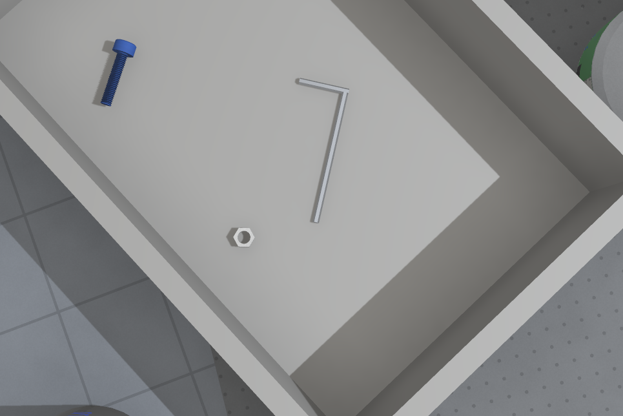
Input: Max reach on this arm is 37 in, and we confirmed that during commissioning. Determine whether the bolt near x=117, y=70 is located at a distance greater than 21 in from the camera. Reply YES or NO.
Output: NO
